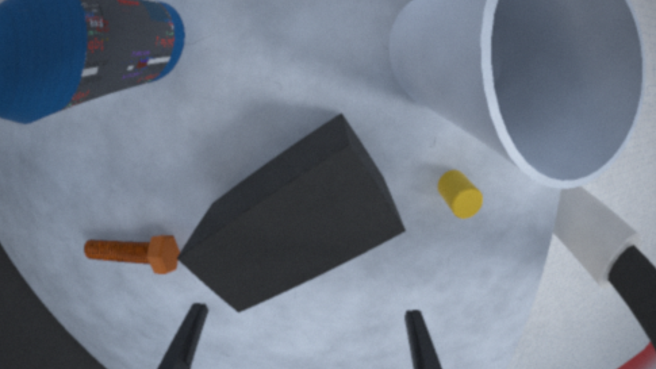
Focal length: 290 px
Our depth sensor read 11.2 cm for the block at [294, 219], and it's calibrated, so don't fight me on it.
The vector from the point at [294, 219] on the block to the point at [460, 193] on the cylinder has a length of 8.8 cm.
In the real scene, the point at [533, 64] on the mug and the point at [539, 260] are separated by 17.4 cm, point to point.
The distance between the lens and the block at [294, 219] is 11.2 cm.
